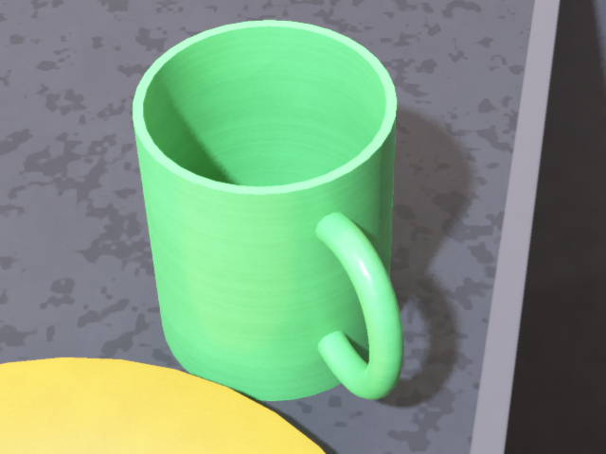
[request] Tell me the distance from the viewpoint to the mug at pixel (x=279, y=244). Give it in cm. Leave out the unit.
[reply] 40.4
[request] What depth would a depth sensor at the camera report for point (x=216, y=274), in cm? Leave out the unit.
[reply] 41.7
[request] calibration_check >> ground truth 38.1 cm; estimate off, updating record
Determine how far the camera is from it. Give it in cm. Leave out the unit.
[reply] 38.1
